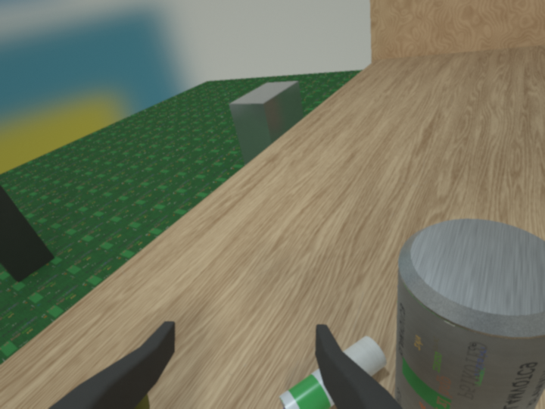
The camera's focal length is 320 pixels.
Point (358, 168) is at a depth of 44.7 centimeters.
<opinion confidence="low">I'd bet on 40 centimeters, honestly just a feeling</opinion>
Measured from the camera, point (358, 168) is 44.7 centimeters away.
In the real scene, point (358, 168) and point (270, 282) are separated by 22.6 centimeters, point to point.
